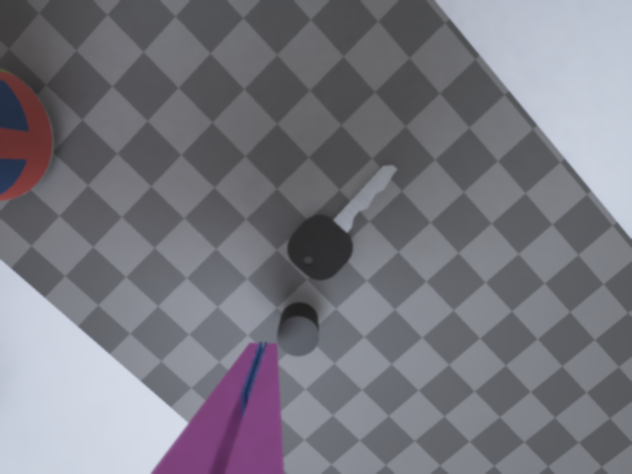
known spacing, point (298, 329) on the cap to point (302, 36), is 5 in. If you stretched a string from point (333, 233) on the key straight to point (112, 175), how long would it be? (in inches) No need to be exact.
It comes to 4 in.
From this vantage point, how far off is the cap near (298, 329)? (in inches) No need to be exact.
It's 6 in away.
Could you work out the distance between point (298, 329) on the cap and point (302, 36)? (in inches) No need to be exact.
You said it's 5 in.
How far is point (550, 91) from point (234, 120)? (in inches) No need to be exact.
It comes to 6 in.
